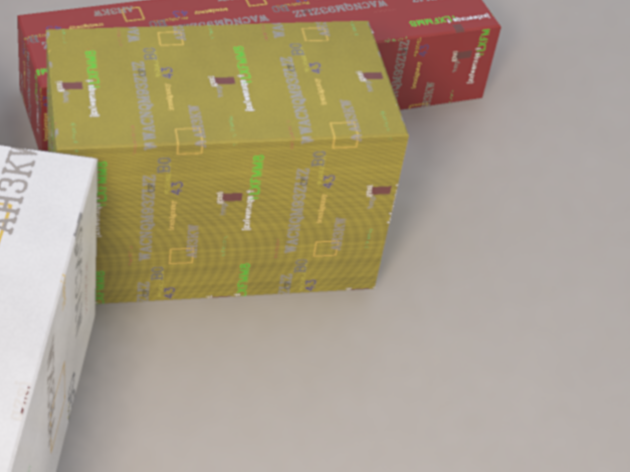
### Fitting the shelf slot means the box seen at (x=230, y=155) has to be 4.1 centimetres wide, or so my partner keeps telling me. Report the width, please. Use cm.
10.2 cm.

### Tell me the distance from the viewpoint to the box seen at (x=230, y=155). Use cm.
45.5 cm.

